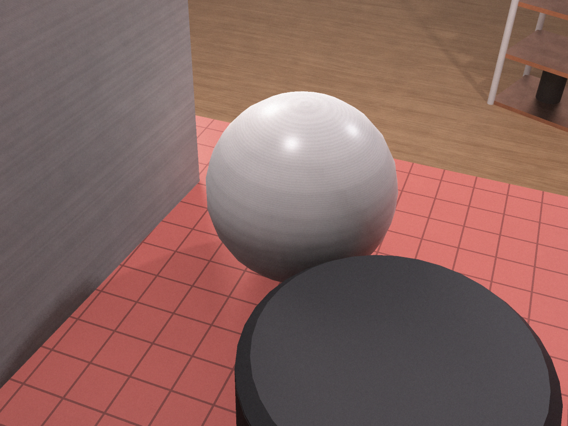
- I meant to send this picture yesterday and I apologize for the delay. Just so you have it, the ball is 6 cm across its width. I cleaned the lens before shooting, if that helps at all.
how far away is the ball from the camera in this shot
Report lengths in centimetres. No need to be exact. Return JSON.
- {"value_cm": 19}
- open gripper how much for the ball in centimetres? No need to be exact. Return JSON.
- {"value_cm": 6}
